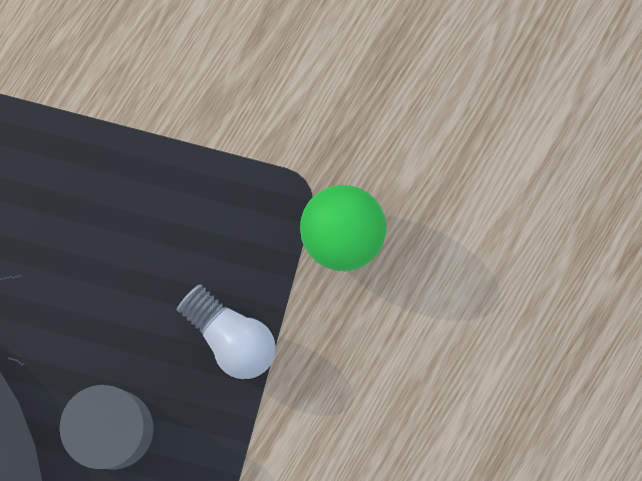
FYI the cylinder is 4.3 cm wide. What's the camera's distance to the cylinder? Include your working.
Real span = 4.3 cm (your figure)
Edge pixels: (60, 426), (152, 426)
Span in the image = 152 − 60 = 92 px
Focal length ≈ 1370 px
Distance = focal length × real span ÷ span in the image = 1370 × 4.3 ÷ 92 = 64.0 cm
